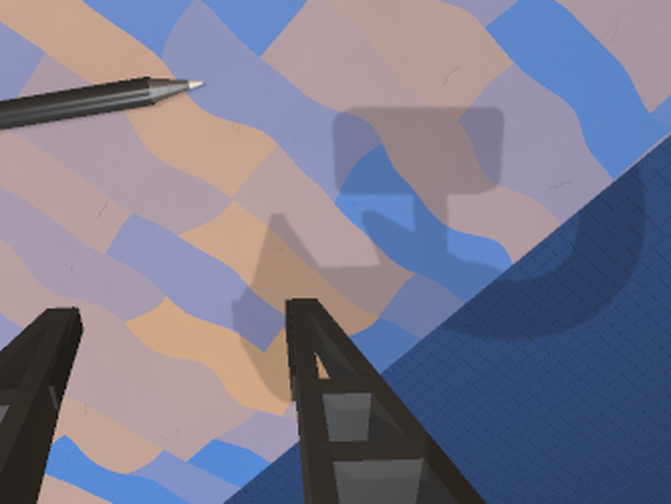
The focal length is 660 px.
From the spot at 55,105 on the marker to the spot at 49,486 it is 25.9 cm.
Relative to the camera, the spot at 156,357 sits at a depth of 36 cm.
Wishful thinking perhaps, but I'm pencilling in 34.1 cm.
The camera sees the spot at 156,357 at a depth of 36 cm.
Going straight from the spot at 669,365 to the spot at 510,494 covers 51.7 cm.
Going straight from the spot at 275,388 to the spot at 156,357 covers 7 cm.
